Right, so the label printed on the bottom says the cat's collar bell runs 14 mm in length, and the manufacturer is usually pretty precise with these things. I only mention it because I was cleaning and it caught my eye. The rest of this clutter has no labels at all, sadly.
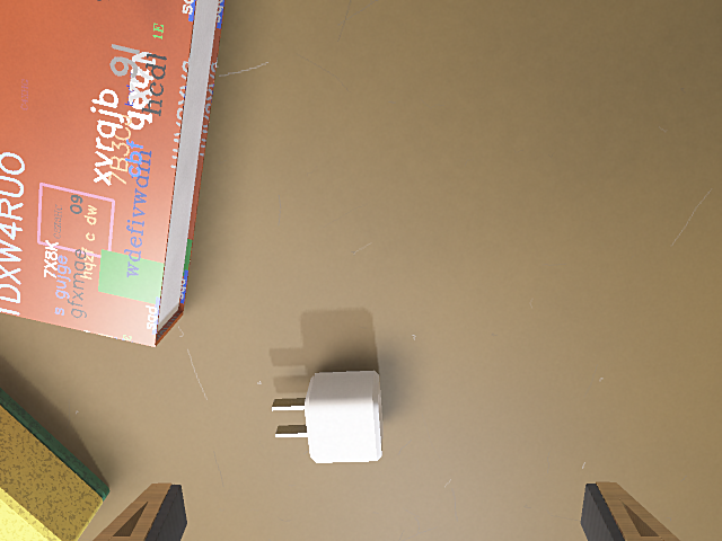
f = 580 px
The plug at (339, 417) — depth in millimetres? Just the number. 221
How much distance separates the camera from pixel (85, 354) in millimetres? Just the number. 249
